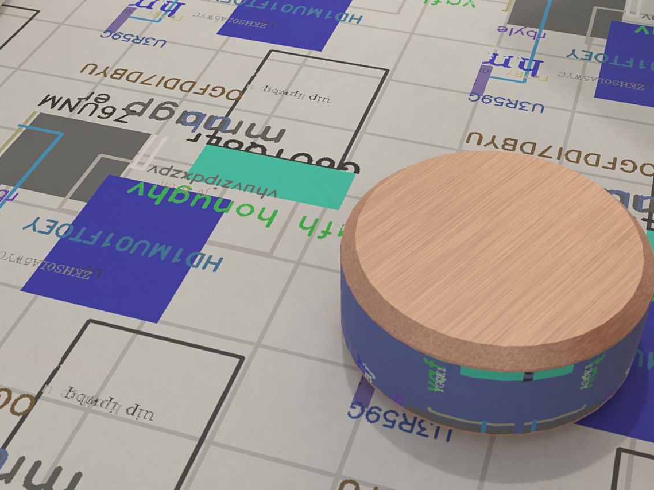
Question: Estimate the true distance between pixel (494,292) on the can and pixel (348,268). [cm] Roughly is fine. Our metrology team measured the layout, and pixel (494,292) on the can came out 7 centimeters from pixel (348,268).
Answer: 7 centimeters

